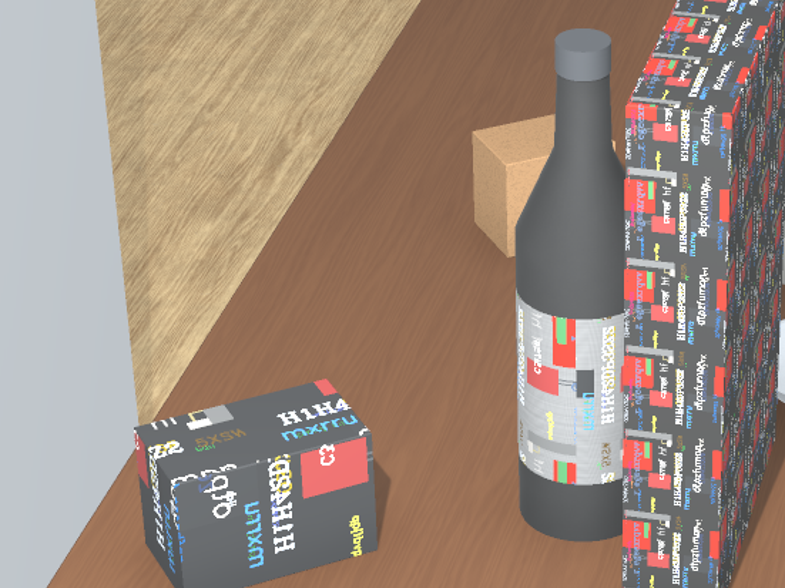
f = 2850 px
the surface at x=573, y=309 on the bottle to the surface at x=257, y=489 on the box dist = 0.2 metres
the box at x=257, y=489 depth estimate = 1.58 metres
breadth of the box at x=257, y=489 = 0.13 metres
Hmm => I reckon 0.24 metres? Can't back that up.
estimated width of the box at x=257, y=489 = 0.13 metres
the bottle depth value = 1.57 metres
